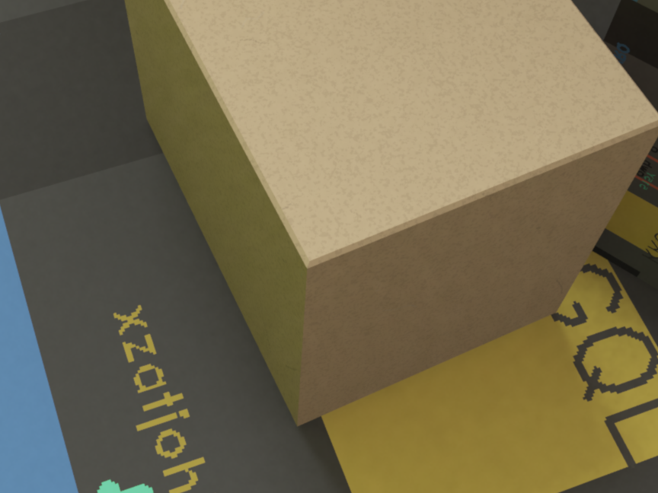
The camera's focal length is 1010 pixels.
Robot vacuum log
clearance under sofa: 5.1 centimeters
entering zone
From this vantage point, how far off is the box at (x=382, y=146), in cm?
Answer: About 18.5 centimeters.
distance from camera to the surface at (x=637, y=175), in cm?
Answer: About 24 centimeters.
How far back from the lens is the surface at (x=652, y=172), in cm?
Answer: About 23.7 centimeters.
